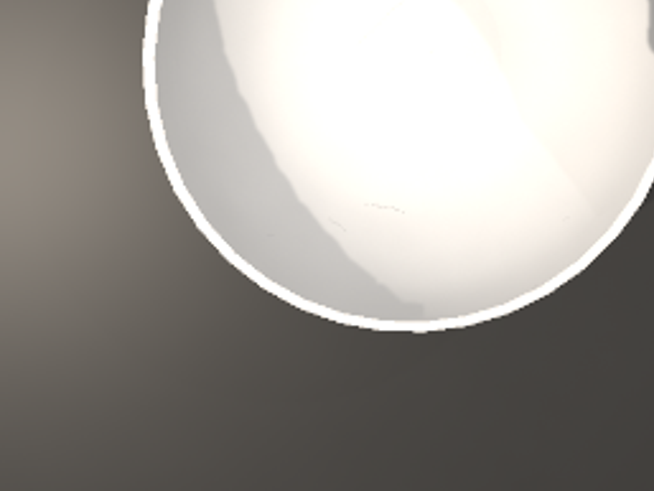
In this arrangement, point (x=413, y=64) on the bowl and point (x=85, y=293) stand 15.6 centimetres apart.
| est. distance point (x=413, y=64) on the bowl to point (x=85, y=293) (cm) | 15.6 |
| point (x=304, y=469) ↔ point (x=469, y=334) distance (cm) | 9.2 |
